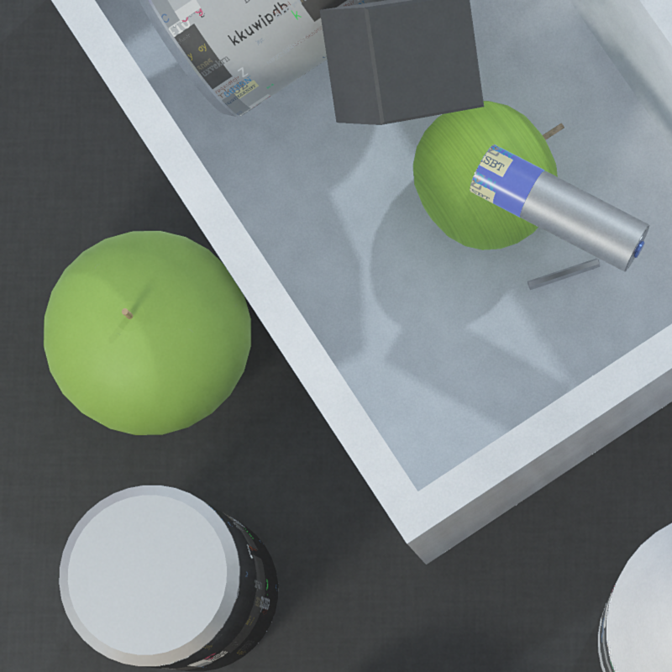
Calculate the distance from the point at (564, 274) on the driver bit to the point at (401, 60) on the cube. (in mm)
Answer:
About 148 millimetres.
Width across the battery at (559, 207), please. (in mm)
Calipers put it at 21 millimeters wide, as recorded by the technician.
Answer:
21 millimetres.
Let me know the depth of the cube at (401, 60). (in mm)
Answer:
About 843 millimetres.
